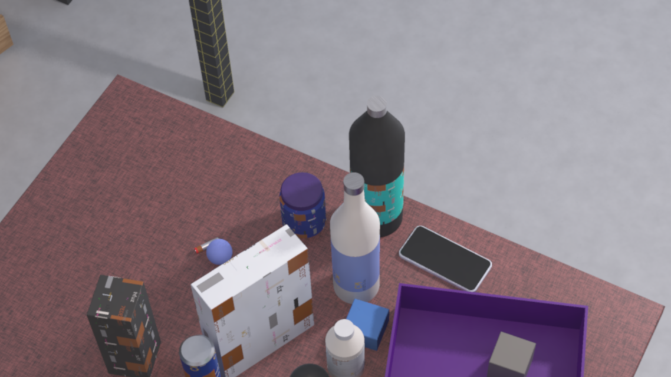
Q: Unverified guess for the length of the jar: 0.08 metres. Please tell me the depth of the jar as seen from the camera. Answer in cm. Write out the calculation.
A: Real size ≈ 11.2 cm
Edges: (300, 172), (305, 237)
Apparent size = √((305 − 300)² + (237 − 172)²) = 65 px
Focal length ≈ 1340 px
Depth = focal length × real size / apparent size = 1340 × 11.2 / 65 = 230.9 cm
